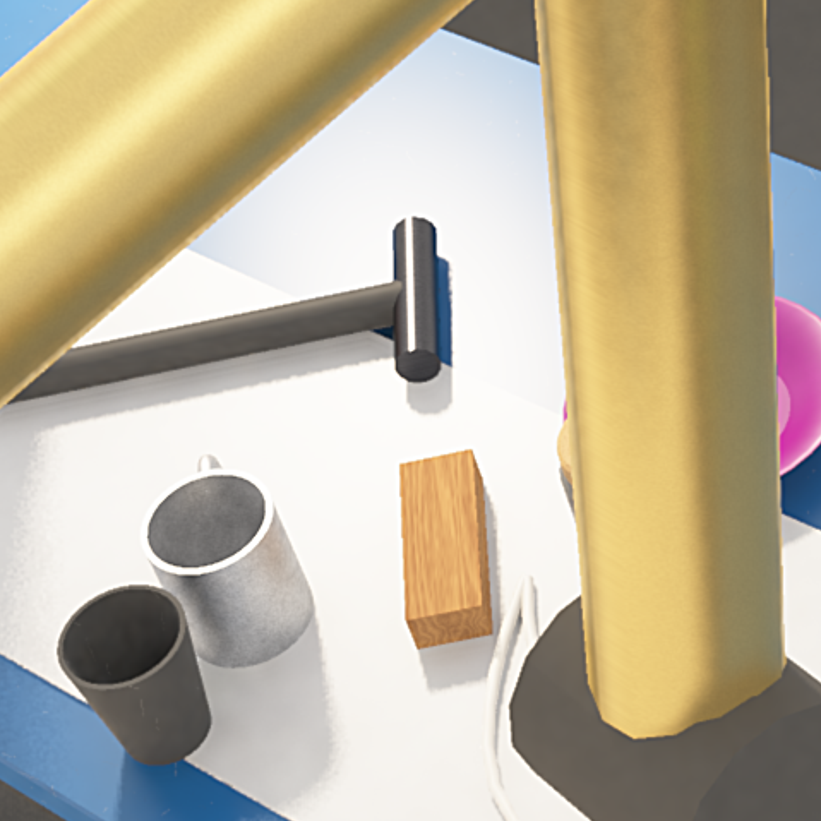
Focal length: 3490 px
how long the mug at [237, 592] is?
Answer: It comes to about 0.3ft.
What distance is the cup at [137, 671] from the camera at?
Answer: 6ft, roughly.
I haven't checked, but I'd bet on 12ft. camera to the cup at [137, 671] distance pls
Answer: I'd estimate 6ft.
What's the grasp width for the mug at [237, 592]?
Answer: Looks like 0.2ft.
